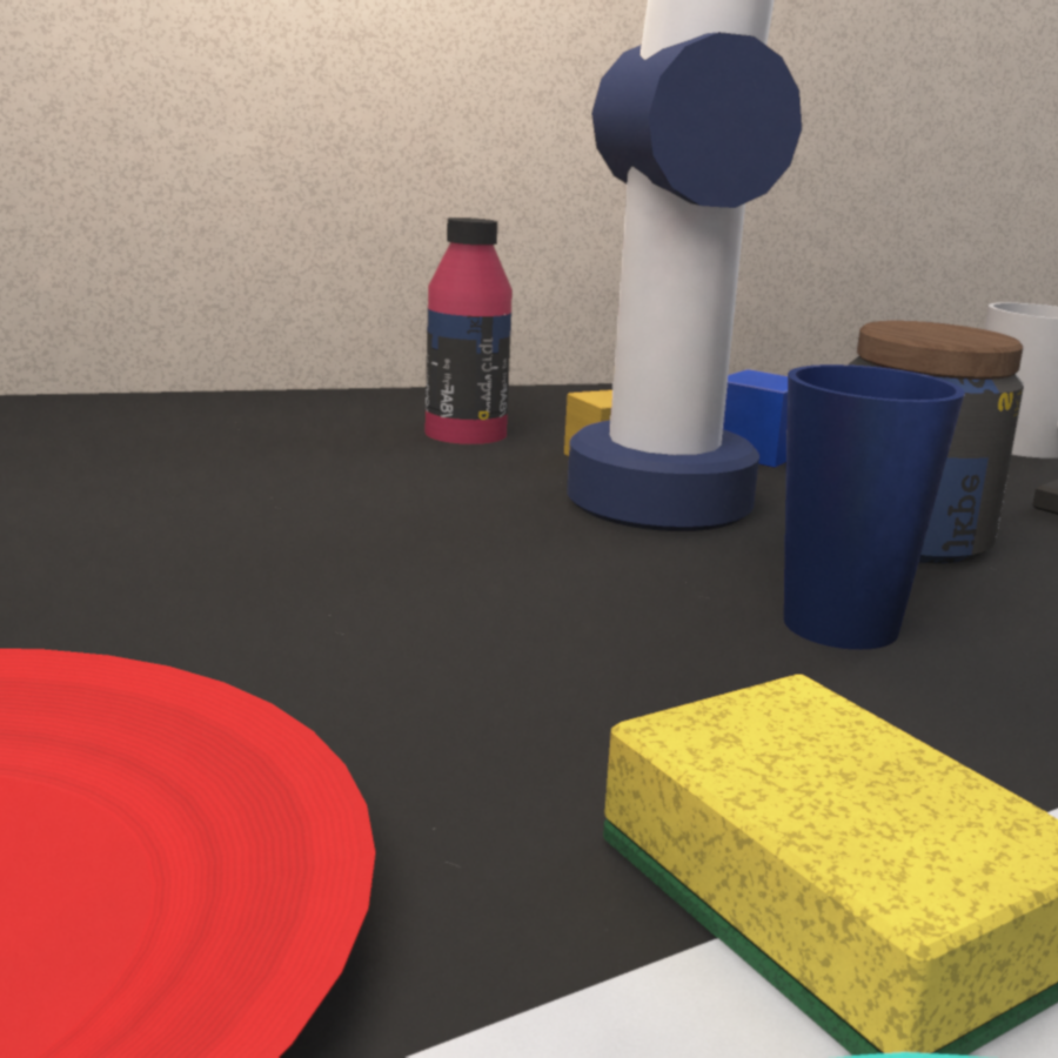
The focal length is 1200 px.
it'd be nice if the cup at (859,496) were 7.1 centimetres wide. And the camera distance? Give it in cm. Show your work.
Real size ~ 5.5 cm
Endpoints: (785, 505), (932, 509)
Size in the image = sqrt((932 - 785)**2 + (509 - 505)**2) = 147 px
Depth = focal length * real size / size in the image = 1200 * 5.5 / 147 = 44.9 cm
